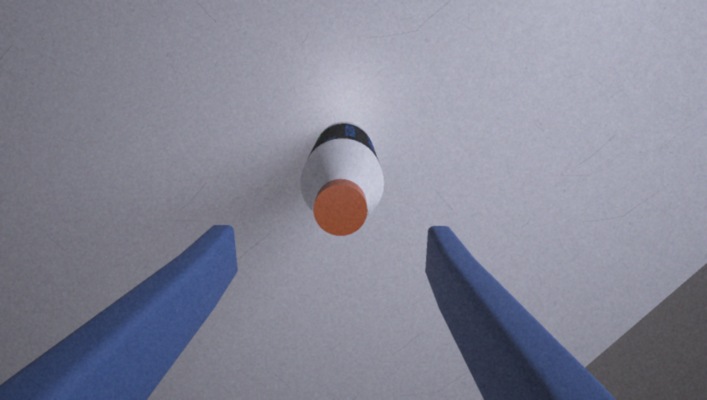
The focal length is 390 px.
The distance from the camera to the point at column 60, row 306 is 0.441 m.
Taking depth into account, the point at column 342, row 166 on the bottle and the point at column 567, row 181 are 0.28 m apart.
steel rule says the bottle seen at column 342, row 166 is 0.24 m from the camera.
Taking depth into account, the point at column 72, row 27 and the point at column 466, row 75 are 0.365 m apart.
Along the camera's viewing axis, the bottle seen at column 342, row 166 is 0.24 m out.
